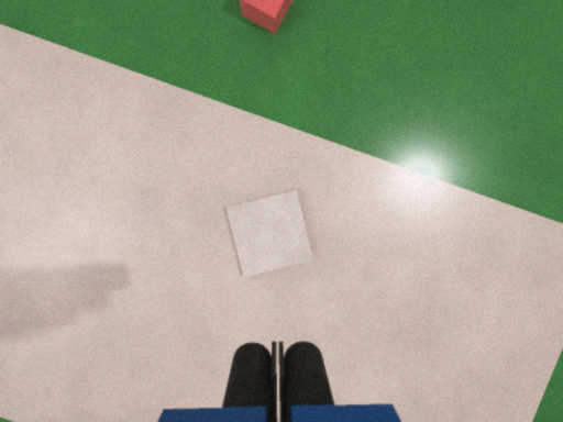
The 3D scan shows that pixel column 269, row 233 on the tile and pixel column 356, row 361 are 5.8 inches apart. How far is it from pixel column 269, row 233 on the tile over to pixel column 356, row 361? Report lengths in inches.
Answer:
5.8 inches
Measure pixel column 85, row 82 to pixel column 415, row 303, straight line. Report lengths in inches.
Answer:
14.2 inches
